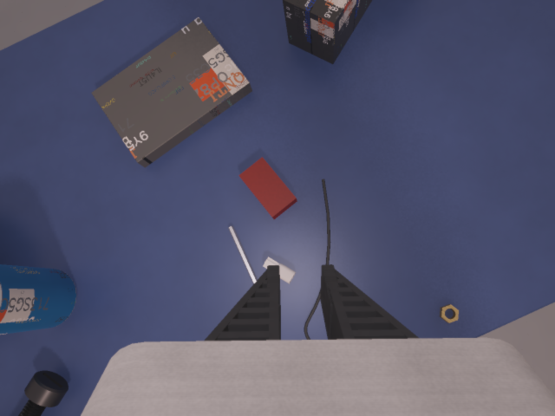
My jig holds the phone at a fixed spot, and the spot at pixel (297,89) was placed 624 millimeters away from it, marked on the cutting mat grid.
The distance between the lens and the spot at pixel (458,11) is 619 millimeters.
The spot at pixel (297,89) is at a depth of 624 millimeters.
